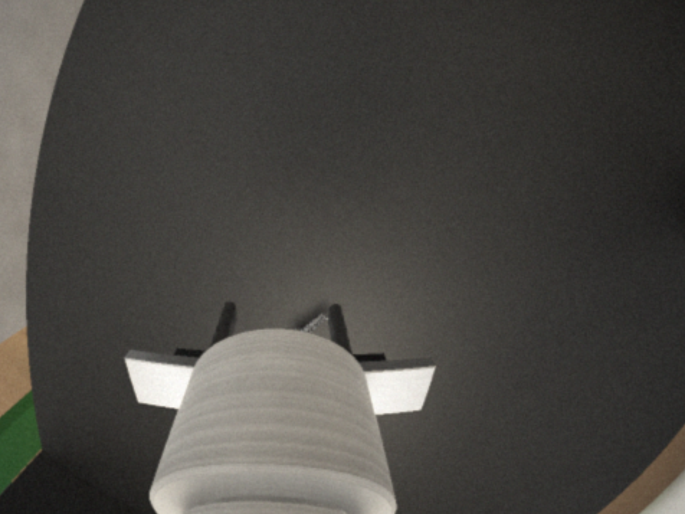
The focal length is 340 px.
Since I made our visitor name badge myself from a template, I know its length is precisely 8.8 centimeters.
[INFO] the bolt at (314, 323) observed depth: 24 centimeters.
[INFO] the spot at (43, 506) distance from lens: 29 centimeters.
